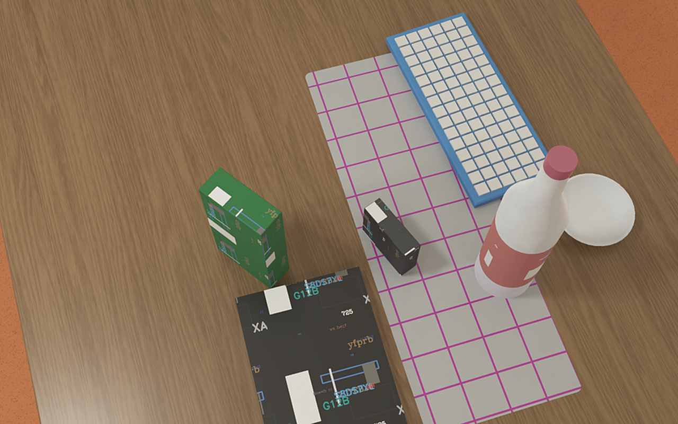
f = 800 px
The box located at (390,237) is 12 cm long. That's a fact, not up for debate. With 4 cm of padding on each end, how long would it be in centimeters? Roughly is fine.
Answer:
20 cm.
